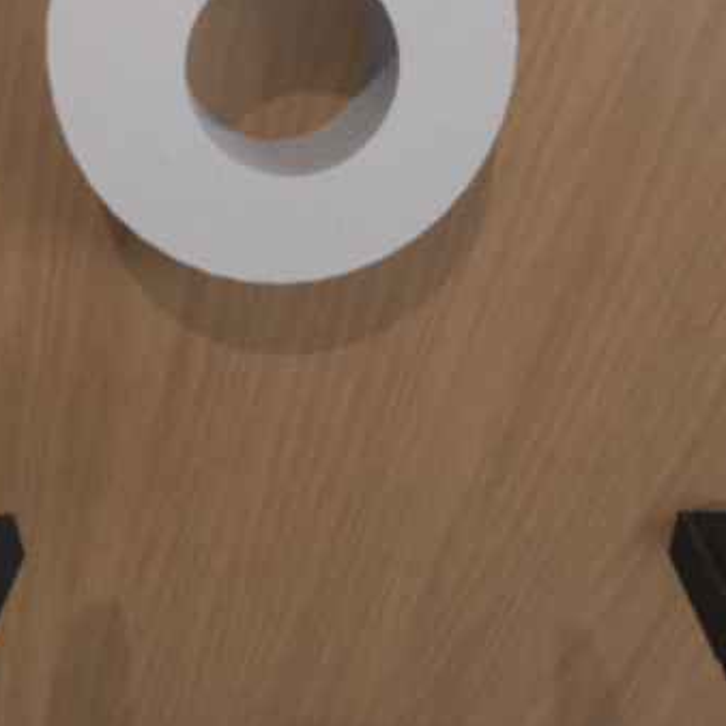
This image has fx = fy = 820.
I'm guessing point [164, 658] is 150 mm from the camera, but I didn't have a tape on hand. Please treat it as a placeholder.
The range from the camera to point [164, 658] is 205 mm.
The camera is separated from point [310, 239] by 133 mm.
